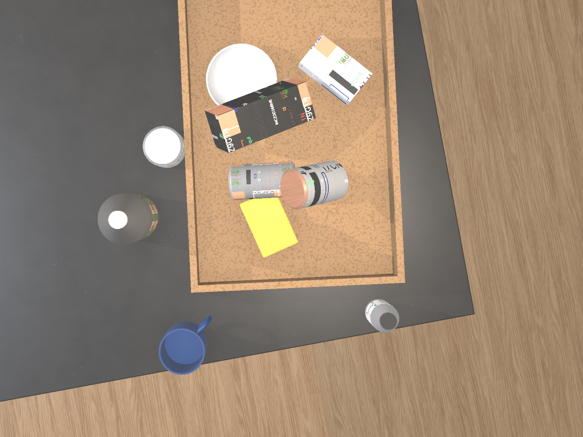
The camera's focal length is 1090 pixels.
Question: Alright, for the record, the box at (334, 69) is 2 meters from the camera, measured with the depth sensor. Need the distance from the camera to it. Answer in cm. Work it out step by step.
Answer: Depth ≈ 200.0 cm (as stated)
So the depth is 200.0 cm.
